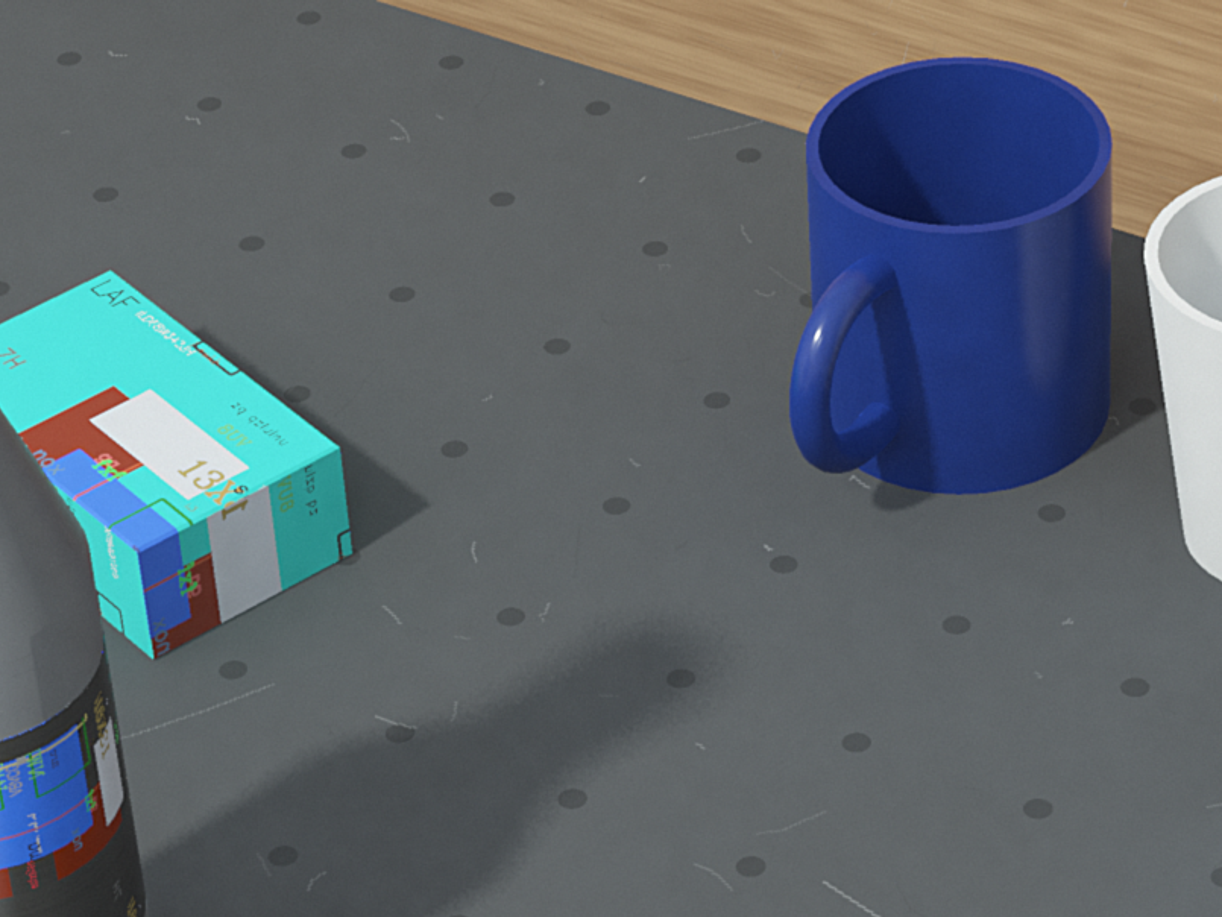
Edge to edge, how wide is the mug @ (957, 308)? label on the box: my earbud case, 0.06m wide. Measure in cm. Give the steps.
Depth ≈ 124.8 cm
Edges: (810, 268), (1111, 282)
Size in pixels = √((1111 - 810)² + (282 - 268)²) = 301 px
Focal length ≈ 5070 px
Physical size = depth · size in pixels / focal length = 124.8 · 301 / 5070 = 7.4 cm
